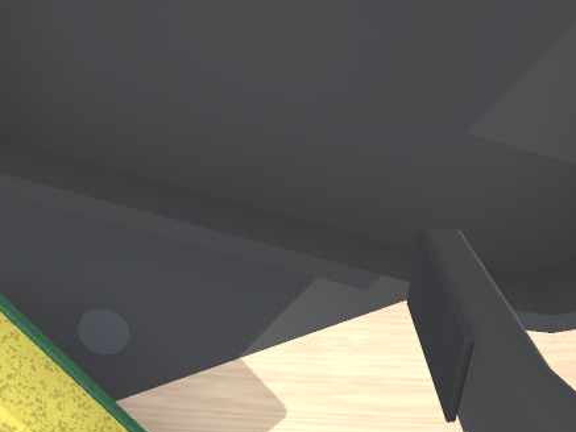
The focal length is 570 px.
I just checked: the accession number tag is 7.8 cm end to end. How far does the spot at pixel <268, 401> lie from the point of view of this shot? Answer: 21.5 cm
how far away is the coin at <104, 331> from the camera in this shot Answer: 20 cm
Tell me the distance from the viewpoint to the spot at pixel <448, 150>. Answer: 18 cm
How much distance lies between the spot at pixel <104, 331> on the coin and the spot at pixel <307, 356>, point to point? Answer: 7.3 cm
